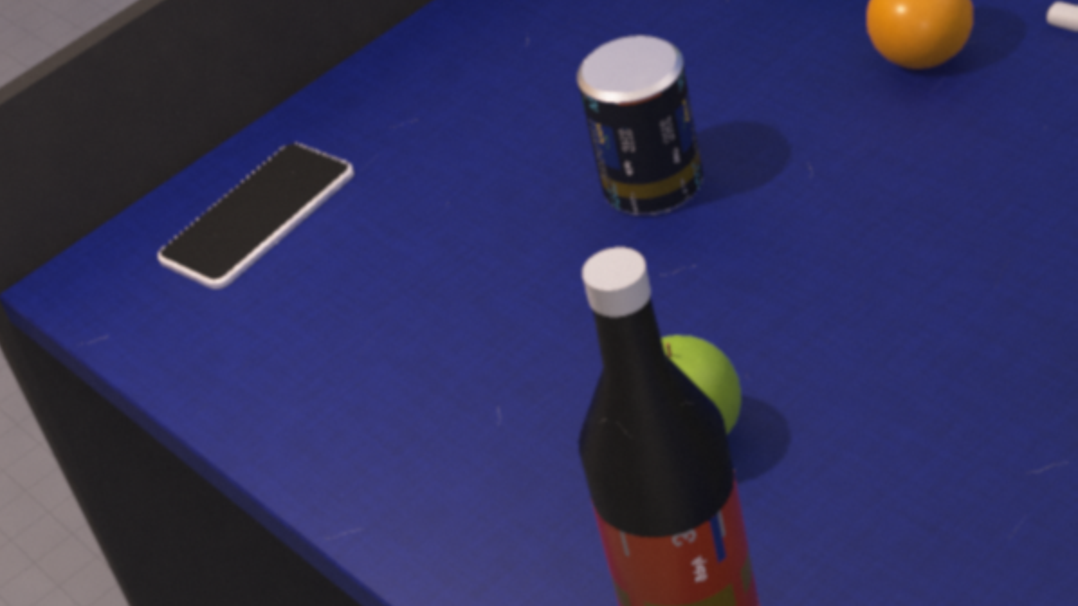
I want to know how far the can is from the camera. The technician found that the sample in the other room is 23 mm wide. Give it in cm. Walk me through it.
Physical size ~ 7.1 cm
Edges: (590, 136), (691, 116)
Size in the image = sqrt((691 - 590)**2 + (136 - 116)**2) = 103 px
Focal length ~ 2050 px
Distance = focal length * physical size / size in the image = 2050 * 7.1 / 103 = 141.3 cm
